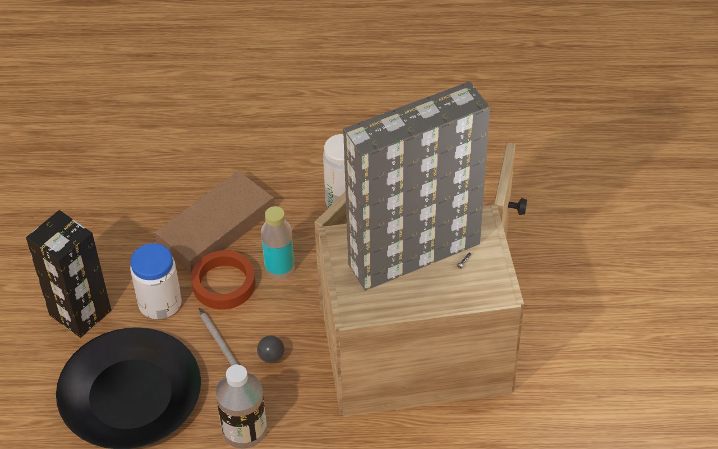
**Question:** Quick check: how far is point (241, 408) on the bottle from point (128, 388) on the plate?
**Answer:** Approximately 0.24 meters.

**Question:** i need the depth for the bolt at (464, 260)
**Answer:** Approximately 2.14 meters.

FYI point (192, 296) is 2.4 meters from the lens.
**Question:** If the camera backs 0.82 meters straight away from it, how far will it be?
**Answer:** 3.22 meters.

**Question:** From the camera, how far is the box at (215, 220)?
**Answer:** Approximately 2.45 meters.

